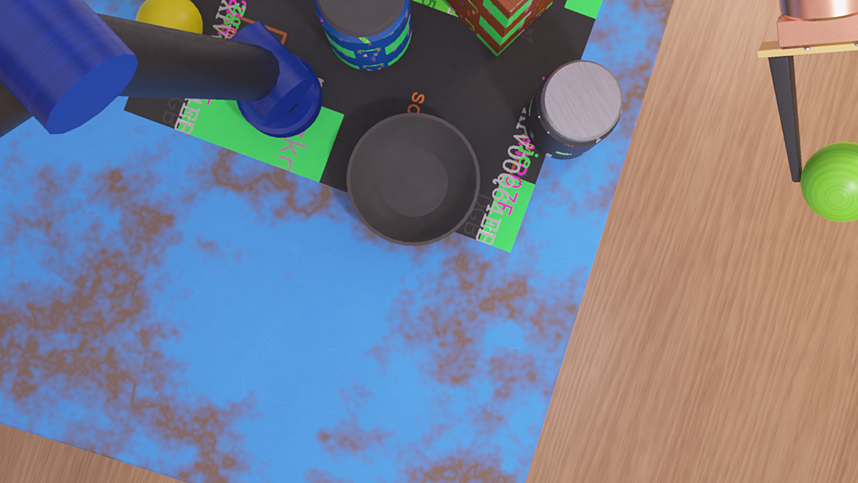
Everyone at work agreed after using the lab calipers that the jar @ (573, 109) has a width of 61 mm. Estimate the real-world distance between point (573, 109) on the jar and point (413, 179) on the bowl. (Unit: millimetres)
171
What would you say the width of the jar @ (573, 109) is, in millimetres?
61
